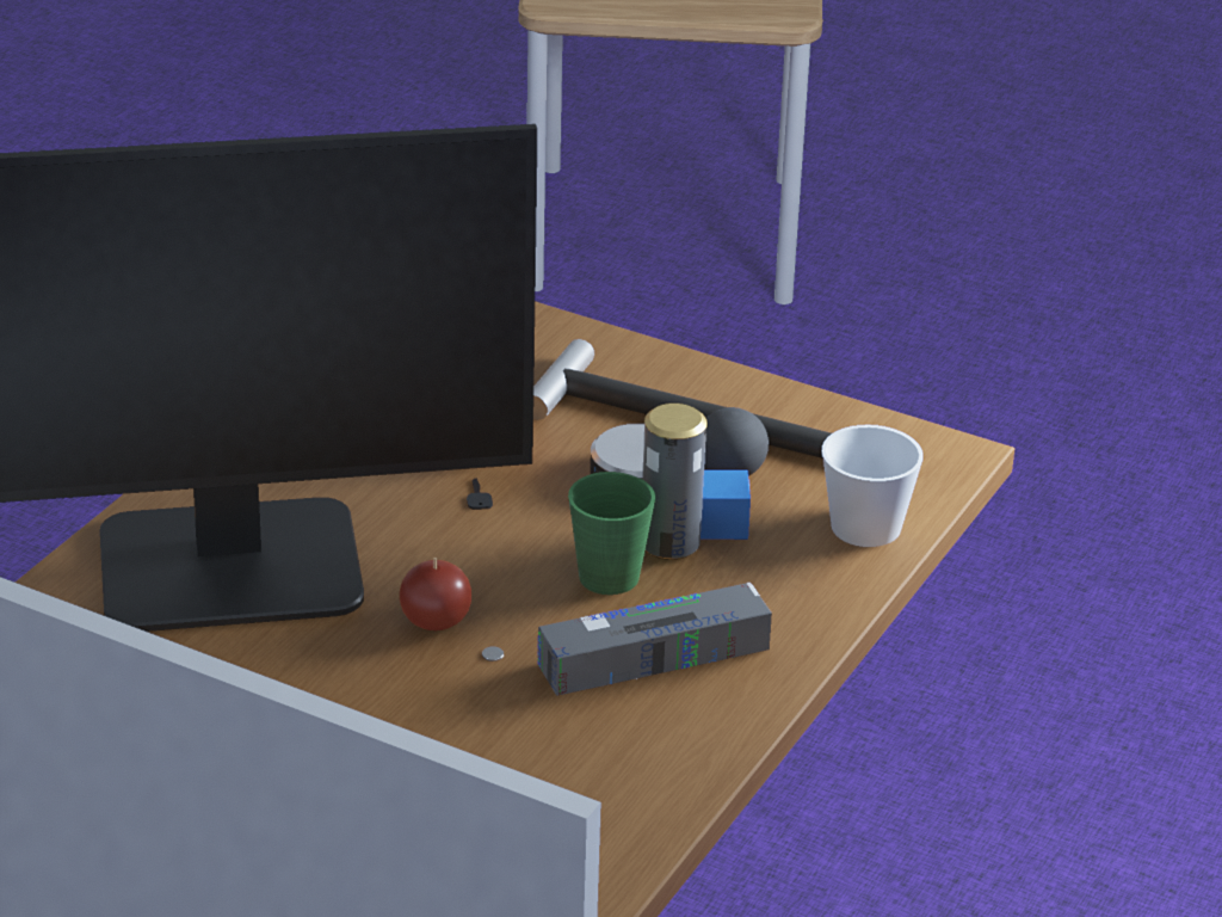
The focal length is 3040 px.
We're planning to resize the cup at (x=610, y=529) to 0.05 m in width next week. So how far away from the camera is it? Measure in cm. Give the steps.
Physical span ≈ 6.3 cm
Opposite edges: (573, 533), (647, 533)
Span in pixels = 647 − 573 = 74 px
Depth = focal length × physical span / span in pixels = 3040 × 6.3 / 74 = 258.8 cm
